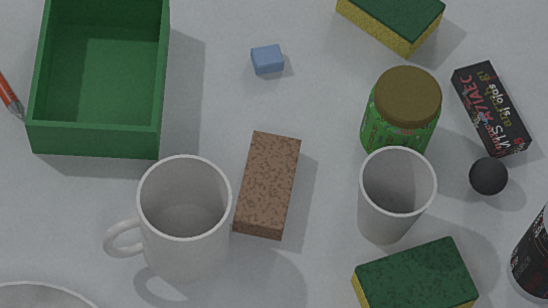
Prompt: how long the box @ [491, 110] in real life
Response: 10.7 cm.

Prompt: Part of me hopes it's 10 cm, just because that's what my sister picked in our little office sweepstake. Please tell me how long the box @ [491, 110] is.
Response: 10.7 cm.

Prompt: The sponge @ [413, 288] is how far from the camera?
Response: 97.7 cm.

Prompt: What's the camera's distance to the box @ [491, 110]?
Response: 109.8 cm.

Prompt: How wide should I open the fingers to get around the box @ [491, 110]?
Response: 4.7 cm.

